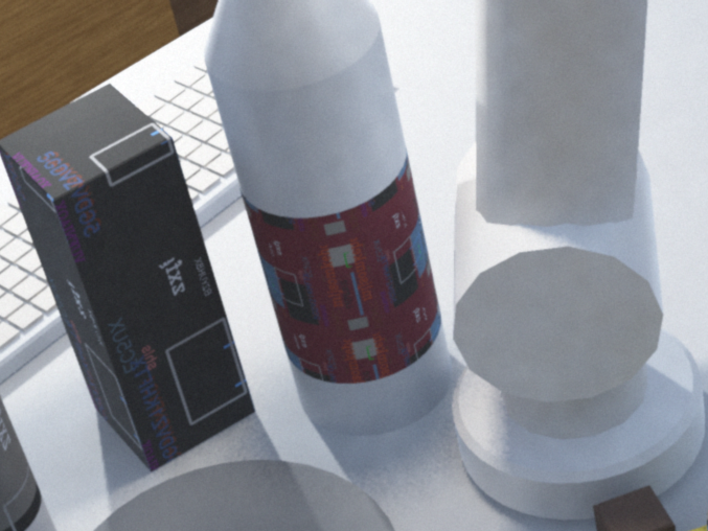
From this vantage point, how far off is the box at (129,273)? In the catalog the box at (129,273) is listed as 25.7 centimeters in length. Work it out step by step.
Real size ≈ 25.7 cm (from the question)
Edge pixels: (69, 103), (198, 443)
Size in pixels = √((198 − 69)² + (443 − 103)²) = 364 px
Focal length ≈ 2000 px
Depth = focal length × real size / size in pixels = 2000 × 25.7 / 364 = 141.2 cm
